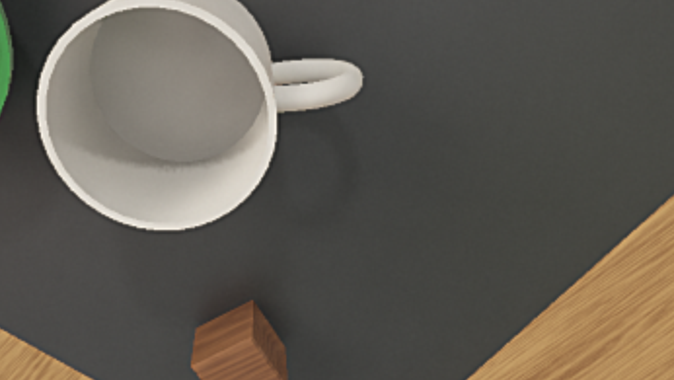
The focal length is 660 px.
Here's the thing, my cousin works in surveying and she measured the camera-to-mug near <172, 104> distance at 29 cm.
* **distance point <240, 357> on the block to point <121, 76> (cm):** 14
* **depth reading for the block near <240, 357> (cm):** 31
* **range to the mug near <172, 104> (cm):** 29
